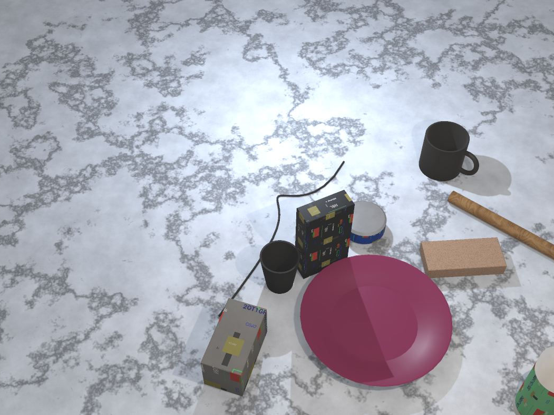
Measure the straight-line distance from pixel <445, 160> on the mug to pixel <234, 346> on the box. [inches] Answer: approximately 22.9 inches
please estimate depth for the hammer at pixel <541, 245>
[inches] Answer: approximately 54 inches
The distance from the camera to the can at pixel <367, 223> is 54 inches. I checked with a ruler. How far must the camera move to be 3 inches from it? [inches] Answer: 51 inches
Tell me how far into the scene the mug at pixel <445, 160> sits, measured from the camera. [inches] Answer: approximately 56.5 inches
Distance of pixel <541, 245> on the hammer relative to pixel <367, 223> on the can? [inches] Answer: approximately 12.5 inches
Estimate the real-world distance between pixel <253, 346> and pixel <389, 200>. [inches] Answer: approximately 17.6 inches
